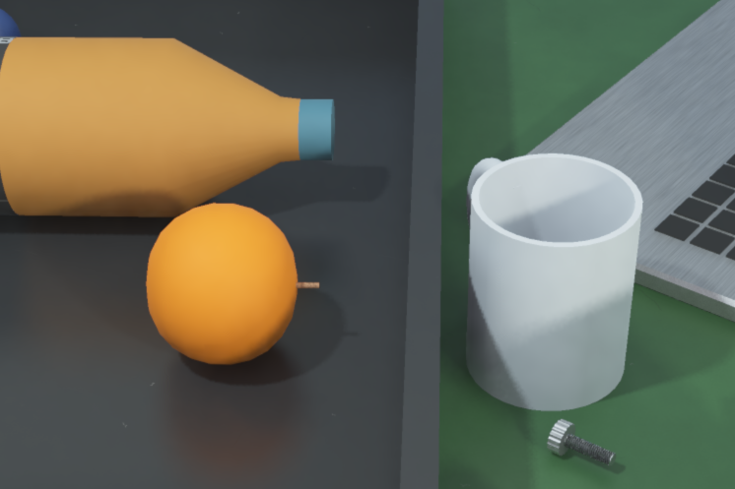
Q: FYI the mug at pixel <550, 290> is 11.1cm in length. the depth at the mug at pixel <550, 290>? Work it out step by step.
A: Real size = 11.1 cm (given)
Edges: (553, 410), (554, 154)
Size in pixels = sqrt((554 - 553)**2 + (410 - 154)**2) = 256 px
Focal length ~ 1590 px
Depth = focal length * real size / size in pixels = 1590 * 11.1 / 256 = 68.9 cm
